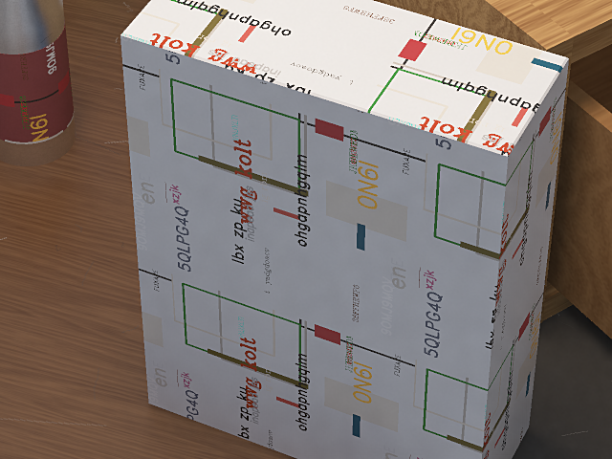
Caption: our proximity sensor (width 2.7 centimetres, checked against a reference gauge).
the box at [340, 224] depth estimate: 82.5 centimetres.
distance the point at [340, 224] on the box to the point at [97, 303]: 21.3 centimetres.
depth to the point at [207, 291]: 88.8 centimetres.
